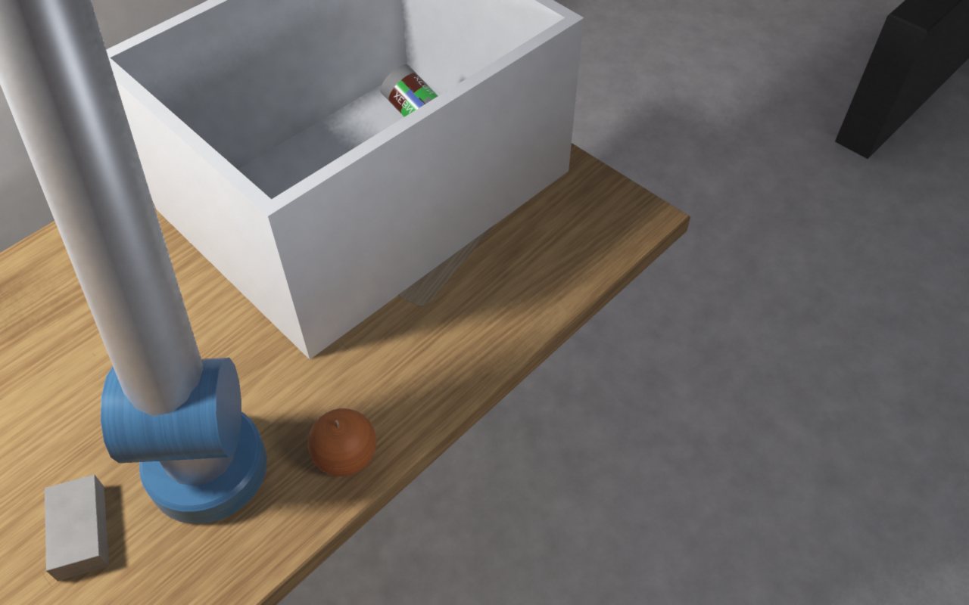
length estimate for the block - 86 millimeters
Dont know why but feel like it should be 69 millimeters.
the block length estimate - 86 millimeters
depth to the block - 782 millimeters
